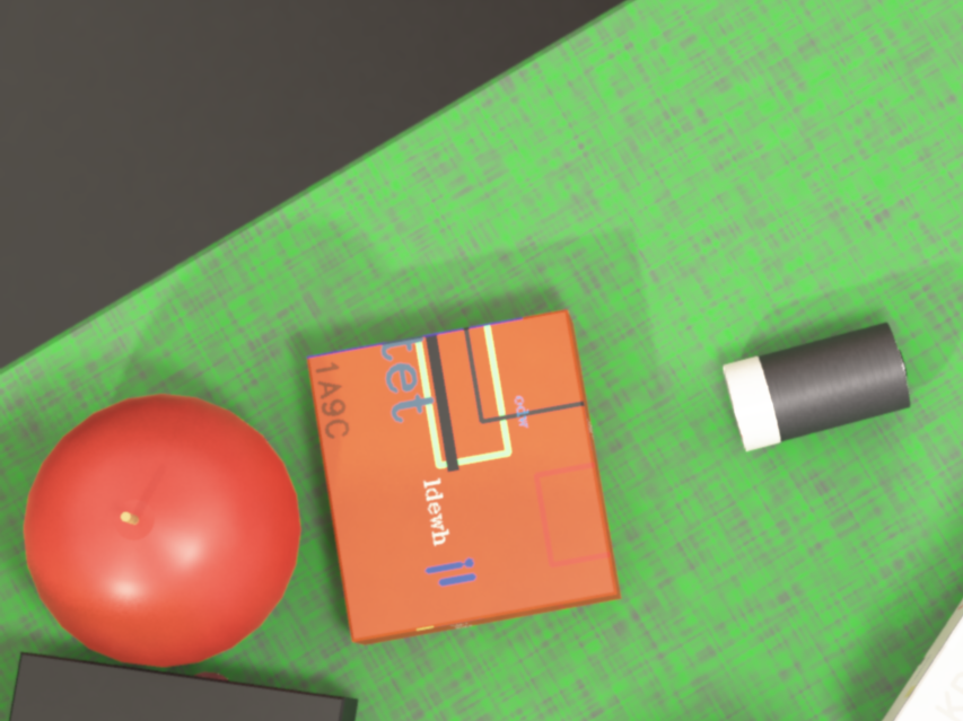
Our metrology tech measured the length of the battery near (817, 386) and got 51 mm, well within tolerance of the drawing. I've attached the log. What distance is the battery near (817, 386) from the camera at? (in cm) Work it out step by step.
True size = 5.1 cm (from the question)
Edge pixels: (732, 408), (904, 363)
Apparent size = sqrt((904 - 732)**2 + (408 - 363)**2) = 178 px
Focal length ~ 2690 px
Distance = focal length * true size / apparent size = 2690 * 5.1 / 178 = 77.1 cm
